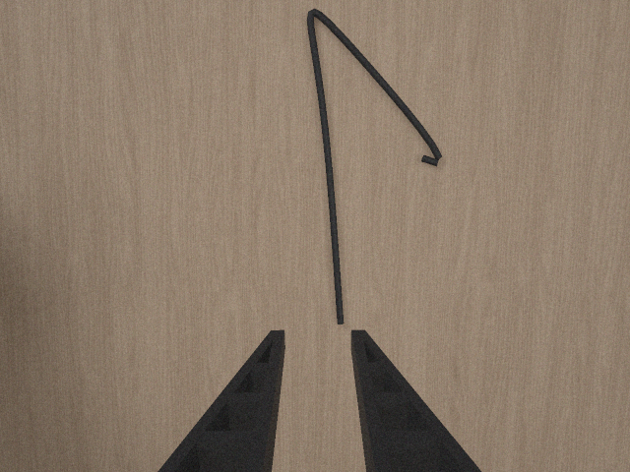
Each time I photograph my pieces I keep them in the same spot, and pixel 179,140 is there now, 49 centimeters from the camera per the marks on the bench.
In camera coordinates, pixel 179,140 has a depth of 49 centimeters.
